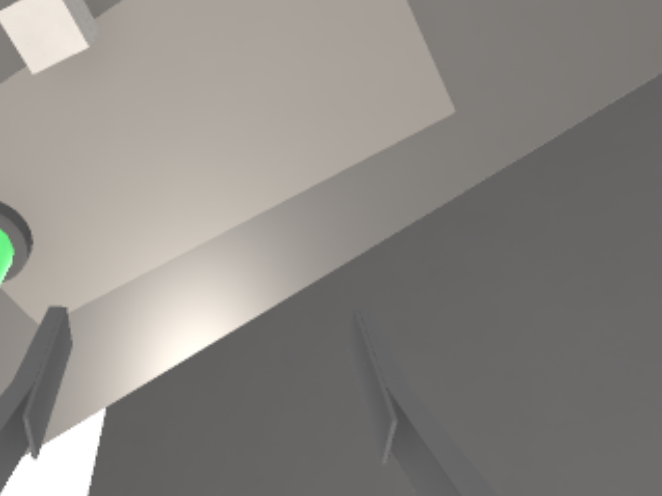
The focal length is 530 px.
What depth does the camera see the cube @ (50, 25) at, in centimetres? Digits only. 32.6
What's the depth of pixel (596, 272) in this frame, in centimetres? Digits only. 61.4
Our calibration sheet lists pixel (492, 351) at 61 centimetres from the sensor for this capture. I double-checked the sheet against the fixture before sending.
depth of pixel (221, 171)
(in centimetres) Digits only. 46.8
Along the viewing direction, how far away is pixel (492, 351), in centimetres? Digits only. 61
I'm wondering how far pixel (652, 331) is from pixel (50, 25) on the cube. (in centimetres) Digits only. 55.3
